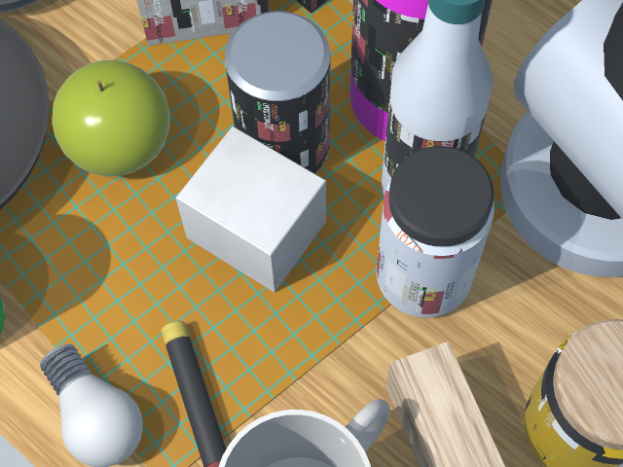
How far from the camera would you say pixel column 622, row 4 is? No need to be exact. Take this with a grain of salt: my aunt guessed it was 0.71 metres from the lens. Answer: Somewhere near 0.64 metres.
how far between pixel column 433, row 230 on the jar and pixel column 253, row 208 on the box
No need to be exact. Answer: Roughly 0.13 metres in a straight line.
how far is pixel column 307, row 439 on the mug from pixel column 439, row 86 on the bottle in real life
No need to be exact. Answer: Roughly 0.22 metres.
